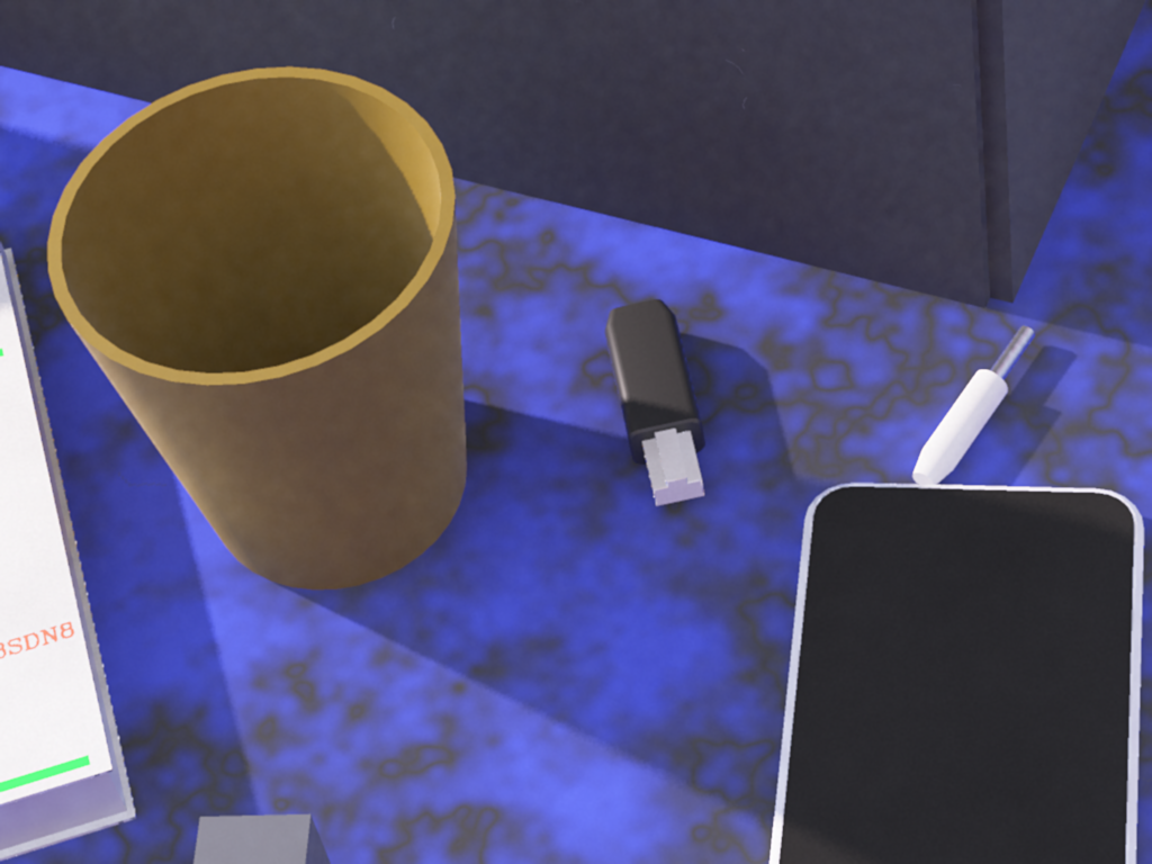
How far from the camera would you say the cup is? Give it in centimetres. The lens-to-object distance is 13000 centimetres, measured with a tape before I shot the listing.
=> I think there's been a mix-up: it looks like 74.1 centimetres, not 13000 centimetres.
